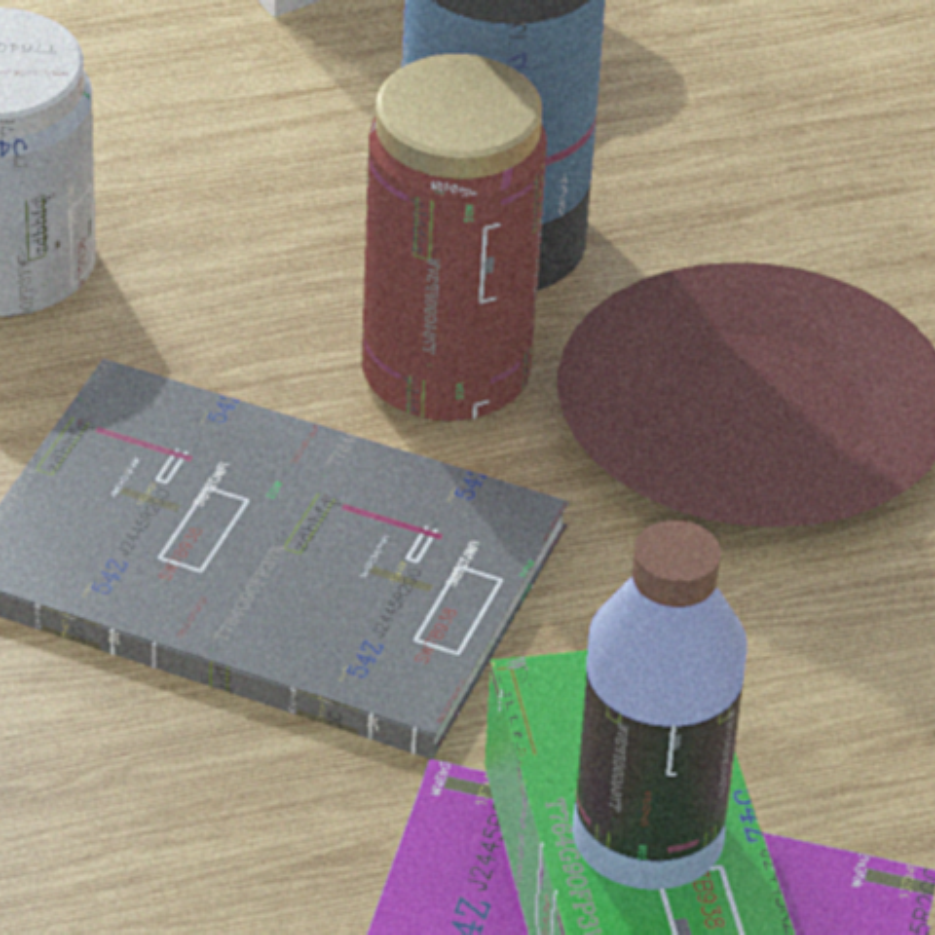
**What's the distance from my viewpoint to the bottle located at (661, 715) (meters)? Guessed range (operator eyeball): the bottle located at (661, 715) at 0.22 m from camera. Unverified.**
1.51 m

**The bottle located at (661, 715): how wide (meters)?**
0.05 m

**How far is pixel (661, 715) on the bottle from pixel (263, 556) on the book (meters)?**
0.34 m

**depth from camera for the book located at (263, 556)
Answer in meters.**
1.81 m

